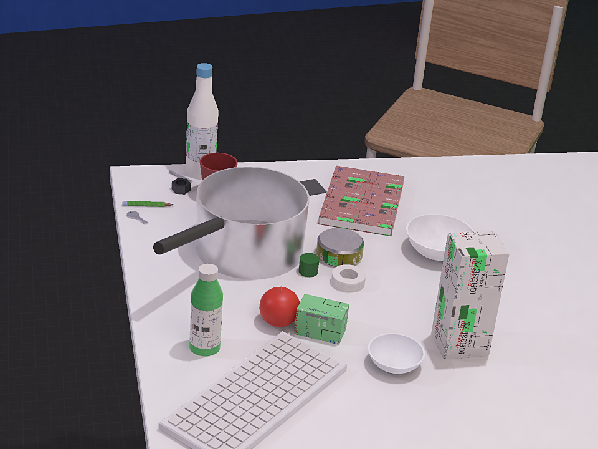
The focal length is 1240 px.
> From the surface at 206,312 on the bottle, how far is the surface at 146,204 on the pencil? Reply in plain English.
roughly 0.47 m
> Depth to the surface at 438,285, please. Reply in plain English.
I'd estimate 2.2 m.
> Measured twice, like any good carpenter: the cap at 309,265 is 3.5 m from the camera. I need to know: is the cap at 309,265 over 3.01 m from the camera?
Yes.
